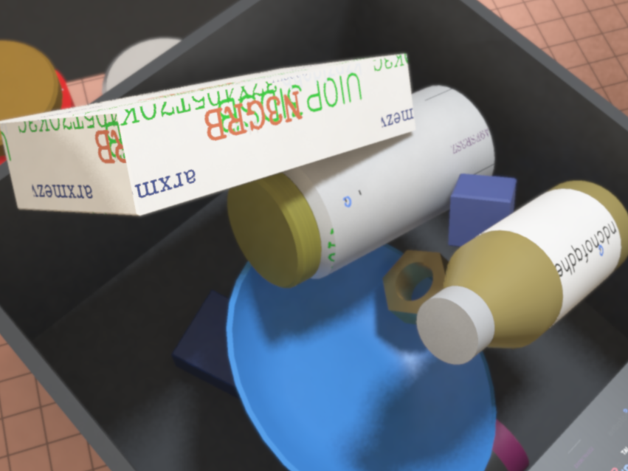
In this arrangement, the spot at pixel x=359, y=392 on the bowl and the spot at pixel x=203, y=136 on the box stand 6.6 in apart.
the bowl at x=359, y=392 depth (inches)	15.4
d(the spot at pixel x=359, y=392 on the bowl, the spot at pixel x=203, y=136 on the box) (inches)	6.6
